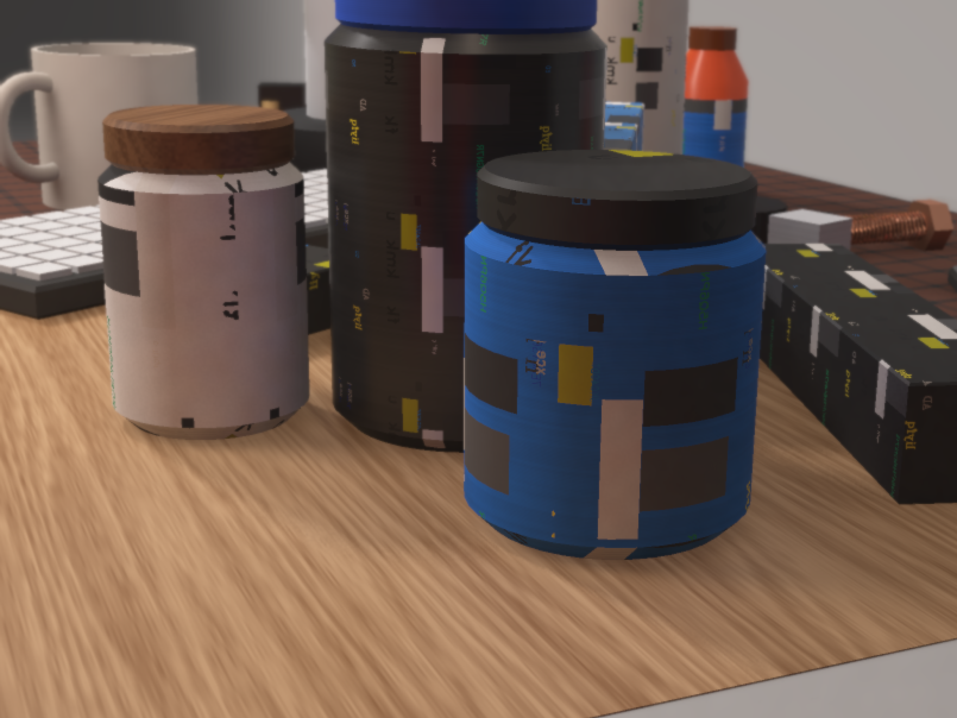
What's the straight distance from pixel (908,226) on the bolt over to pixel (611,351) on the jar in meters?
0.456
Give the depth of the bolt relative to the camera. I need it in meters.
0.793
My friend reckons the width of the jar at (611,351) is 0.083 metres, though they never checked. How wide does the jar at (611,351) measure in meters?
0.078
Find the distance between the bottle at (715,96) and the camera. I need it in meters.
0.922
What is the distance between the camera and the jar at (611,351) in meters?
0.375
